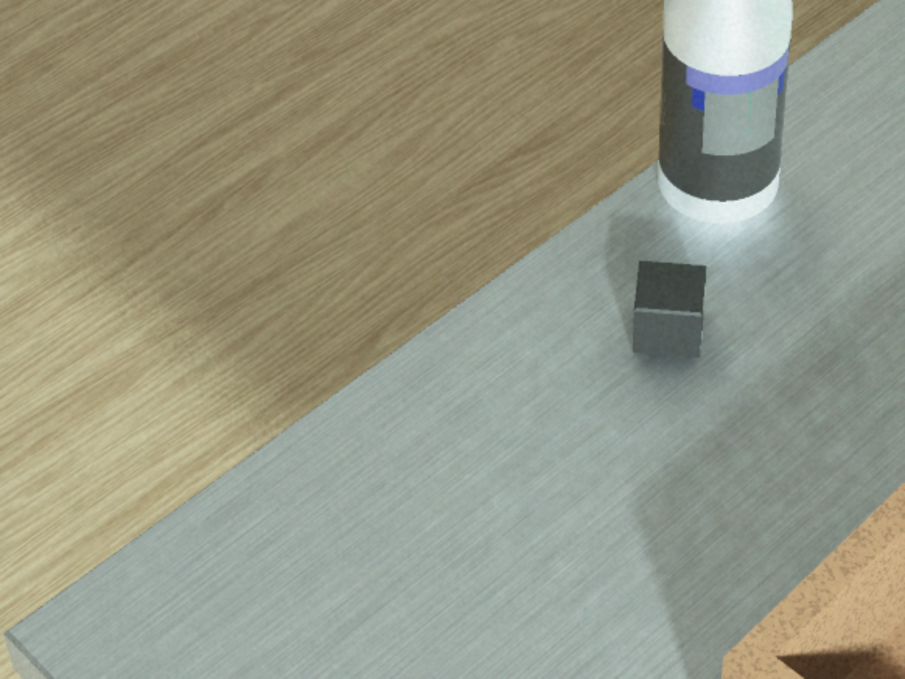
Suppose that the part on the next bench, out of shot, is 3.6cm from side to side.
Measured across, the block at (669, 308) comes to 3cm.
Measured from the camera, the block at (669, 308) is 106.9cm away.
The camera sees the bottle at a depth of 108cm.
